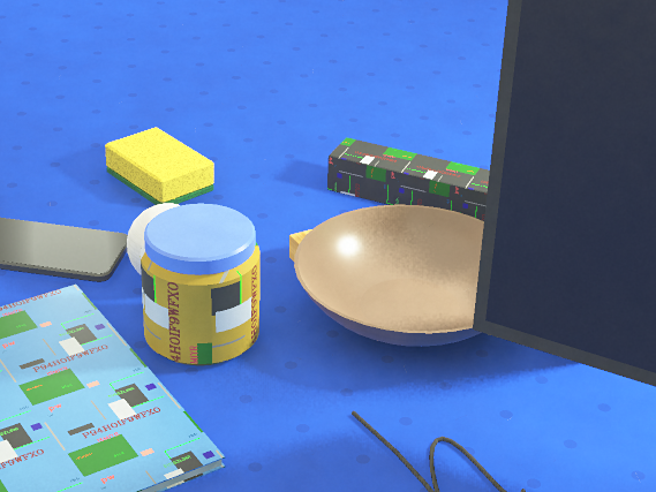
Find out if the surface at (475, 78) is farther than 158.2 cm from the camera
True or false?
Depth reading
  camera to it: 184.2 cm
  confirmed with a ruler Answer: true
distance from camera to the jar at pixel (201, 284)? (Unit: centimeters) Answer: 120.2 cm
